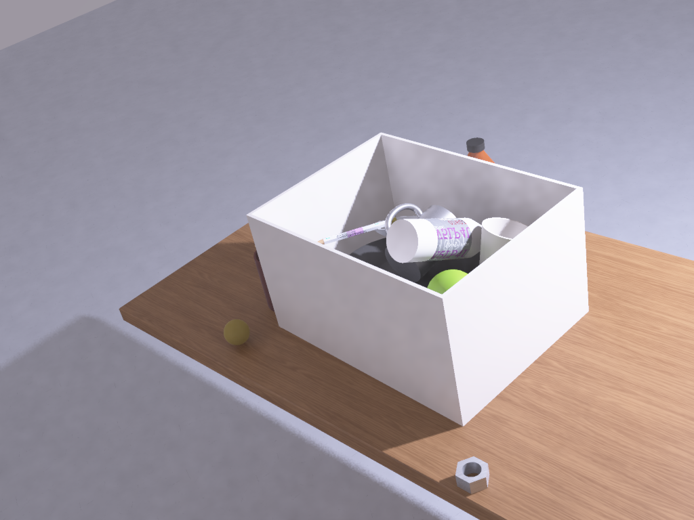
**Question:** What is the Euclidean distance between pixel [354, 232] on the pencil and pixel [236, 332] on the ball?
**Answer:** About 9.8 inches, straight-line.

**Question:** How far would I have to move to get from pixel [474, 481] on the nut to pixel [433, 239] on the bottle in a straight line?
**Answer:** About 12.9 inches, straight-line.

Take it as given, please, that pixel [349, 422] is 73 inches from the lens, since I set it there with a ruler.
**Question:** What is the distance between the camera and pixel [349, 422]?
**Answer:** 73 inches.

